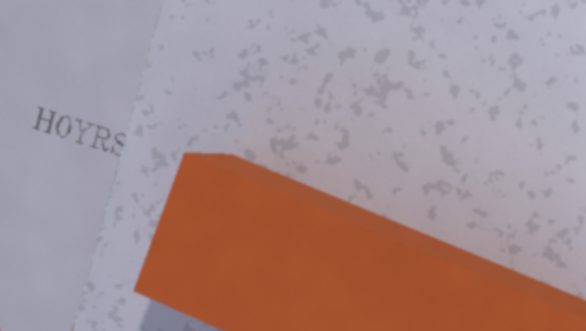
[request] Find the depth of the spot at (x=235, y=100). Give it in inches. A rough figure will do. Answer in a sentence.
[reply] Along the camera's viewing axis, the spot at (x=235, y=100) is 8 inches out.
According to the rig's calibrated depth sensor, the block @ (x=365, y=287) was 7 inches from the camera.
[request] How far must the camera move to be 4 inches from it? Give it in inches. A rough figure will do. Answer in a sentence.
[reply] That comes to 3 inches.
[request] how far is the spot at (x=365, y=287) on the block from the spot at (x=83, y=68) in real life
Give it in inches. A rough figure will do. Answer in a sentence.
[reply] As the crow flies, the spot at (x=365, y=287) on the block to the spot at (x=83, y=68) is 4 inches.
